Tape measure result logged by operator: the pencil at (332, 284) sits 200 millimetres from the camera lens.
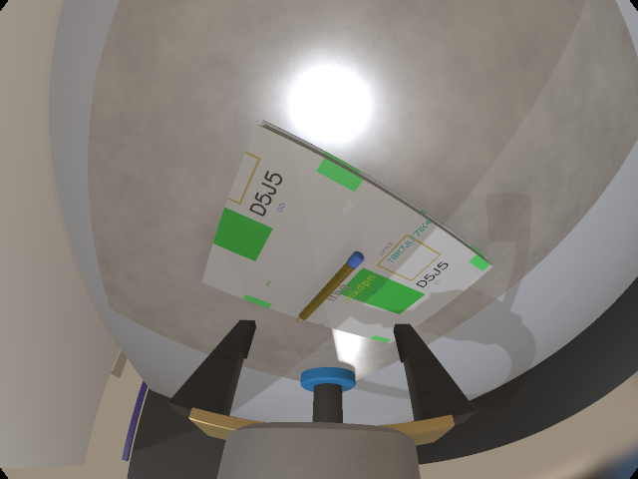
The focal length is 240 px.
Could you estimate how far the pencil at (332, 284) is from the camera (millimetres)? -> 200 millimetres
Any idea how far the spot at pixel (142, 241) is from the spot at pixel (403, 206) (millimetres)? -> 246 millimetres
